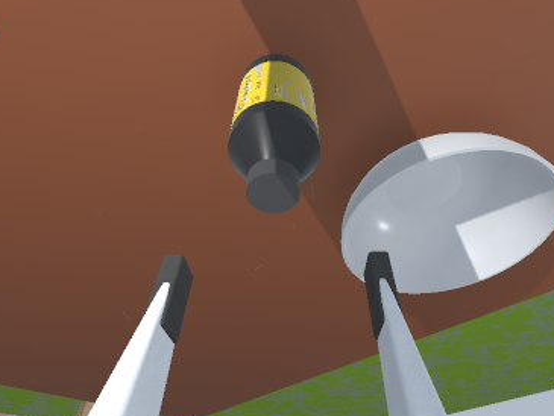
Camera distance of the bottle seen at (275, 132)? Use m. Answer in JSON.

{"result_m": 0.189}

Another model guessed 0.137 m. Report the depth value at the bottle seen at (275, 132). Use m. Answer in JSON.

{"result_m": 0.189}

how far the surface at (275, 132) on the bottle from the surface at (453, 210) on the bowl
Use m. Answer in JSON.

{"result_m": 0.266}

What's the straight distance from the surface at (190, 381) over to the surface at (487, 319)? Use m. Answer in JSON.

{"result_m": 2.192}

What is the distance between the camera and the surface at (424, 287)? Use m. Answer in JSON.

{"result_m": 0.357}

